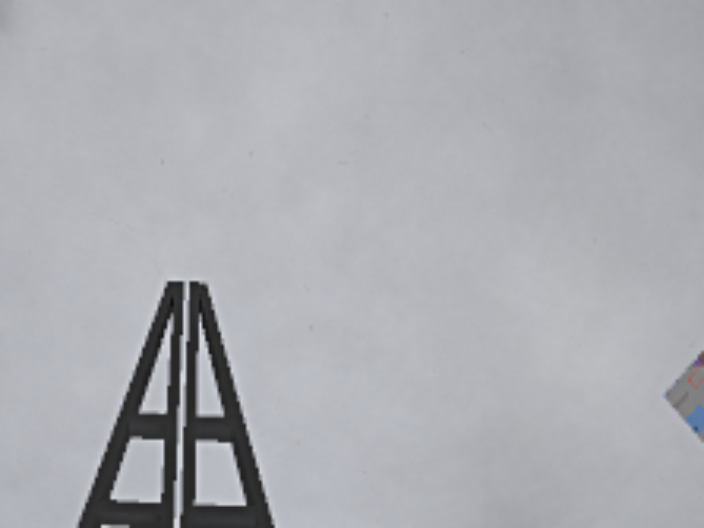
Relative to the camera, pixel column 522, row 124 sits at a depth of 346 mm.
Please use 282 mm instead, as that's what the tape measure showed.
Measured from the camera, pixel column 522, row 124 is 282 mm away.
